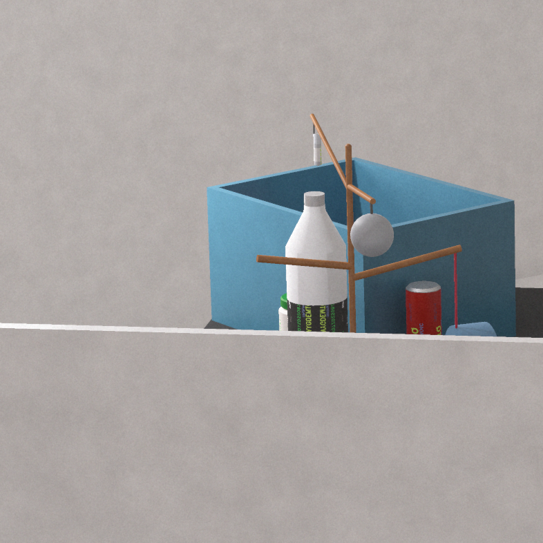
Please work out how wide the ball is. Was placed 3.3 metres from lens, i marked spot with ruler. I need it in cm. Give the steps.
Depth ≈ 330.0 cm (as stated)
Edges: (350, 235), (393, 235)
Apparent size = 393 − 350 = 43 px
Focal length ≈ 3100 px
Real size = depth × apparent size ÷ focal length = 330.0 × 43 ÷ 3100 = 4.6 cm
